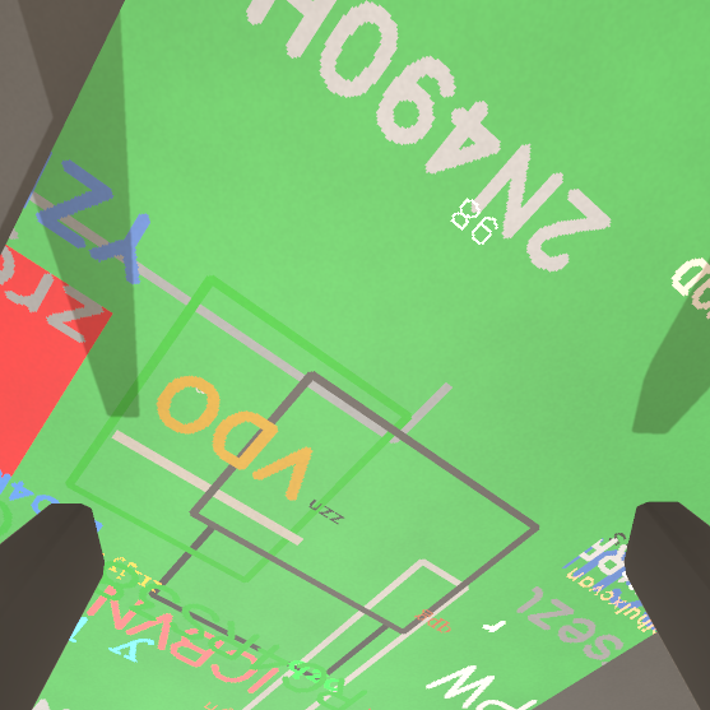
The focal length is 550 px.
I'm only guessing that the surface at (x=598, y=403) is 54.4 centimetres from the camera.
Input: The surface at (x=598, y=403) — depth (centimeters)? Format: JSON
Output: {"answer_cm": 9.8}
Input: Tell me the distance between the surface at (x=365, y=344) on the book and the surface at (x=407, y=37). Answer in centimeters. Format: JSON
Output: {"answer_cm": 4.6}
